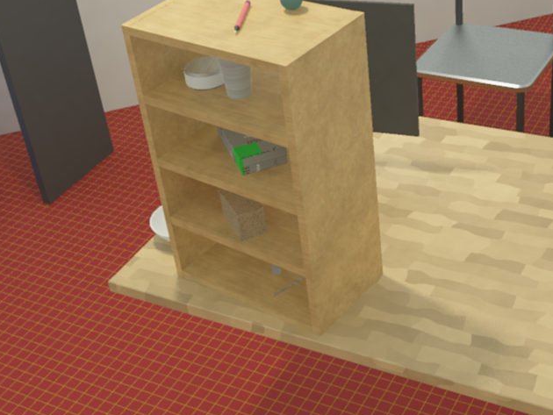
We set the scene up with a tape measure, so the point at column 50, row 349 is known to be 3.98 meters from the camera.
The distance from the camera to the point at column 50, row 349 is 3.98 meters.
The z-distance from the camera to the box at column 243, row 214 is 2.42 meters.
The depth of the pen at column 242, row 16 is 2.21 meters.
